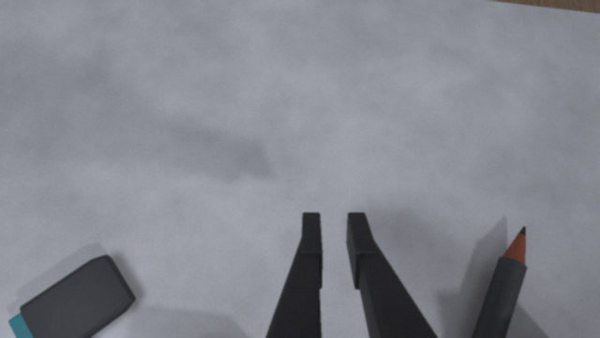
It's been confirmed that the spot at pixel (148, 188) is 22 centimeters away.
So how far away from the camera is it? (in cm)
22
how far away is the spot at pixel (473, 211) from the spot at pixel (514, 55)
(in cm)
13.9
